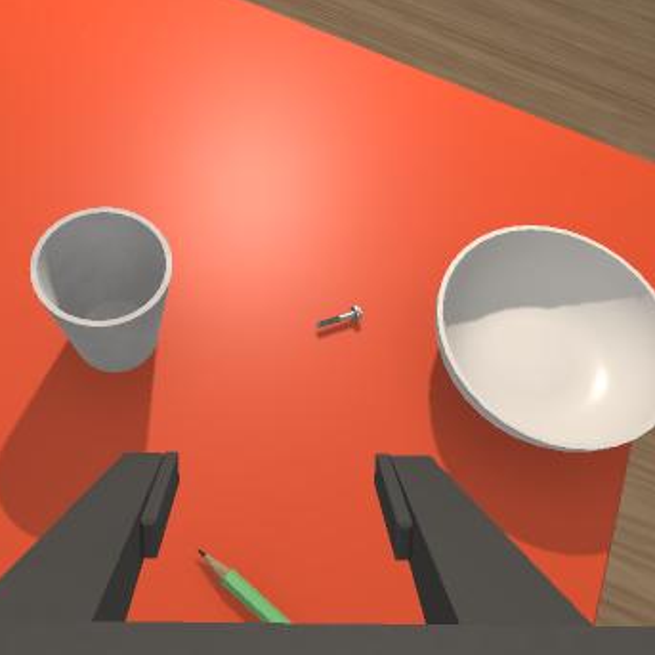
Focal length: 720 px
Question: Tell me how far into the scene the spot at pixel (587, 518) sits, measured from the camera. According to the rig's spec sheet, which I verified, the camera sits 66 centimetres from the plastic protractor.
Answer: 40.9 centimetres, roughly.

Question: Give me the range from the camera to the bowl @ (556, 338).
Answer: Its depth is about 45.4 centimetres.

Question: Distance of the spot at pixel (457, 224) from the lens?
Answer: About 48.7 centimetres.

